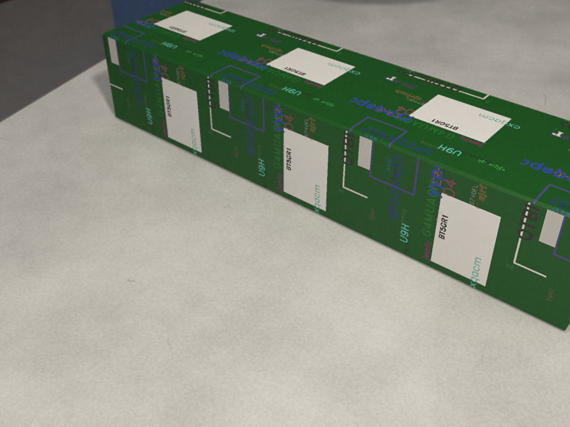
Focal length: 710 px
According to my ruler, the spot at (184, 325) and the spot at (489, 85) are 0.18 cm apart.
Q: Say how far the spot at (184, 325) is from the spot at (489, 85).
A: That 0.18 cm doesn't fit this picture. I'd estimate 0.184 meters.
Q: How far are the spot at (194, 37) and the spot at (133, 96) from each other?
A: 0.033 meters
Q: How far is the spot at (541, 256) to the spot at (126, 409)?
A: 0.111 meters
